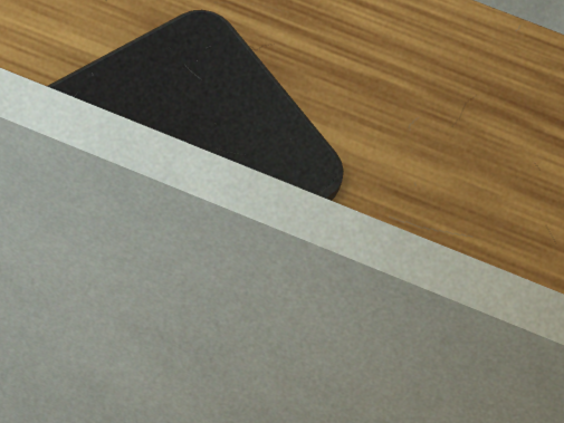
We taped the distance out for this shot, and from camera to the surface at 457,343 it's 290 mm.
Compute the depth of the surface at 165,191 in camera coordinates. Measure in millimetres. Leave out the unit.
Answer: 285
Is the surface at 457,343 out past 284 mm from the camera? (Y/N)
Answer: Y
